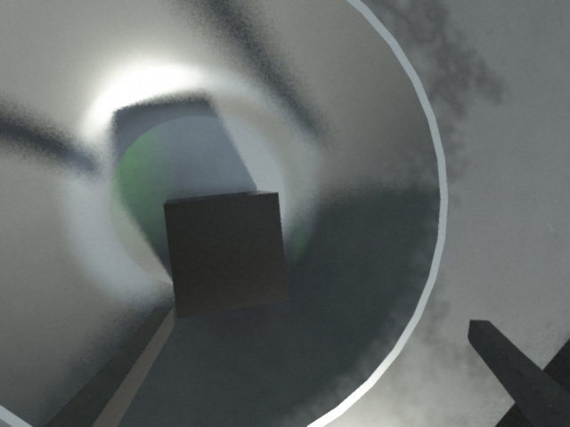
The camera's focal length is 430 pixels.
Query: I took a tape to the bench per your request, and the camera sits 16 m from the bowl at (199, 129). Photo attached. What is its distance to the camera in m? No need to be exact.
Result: 16 m can't be right. It looks like about 0.18 m.
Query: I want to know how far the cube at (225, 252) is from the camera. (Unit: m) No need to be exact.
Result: Looks like 0.14 m.
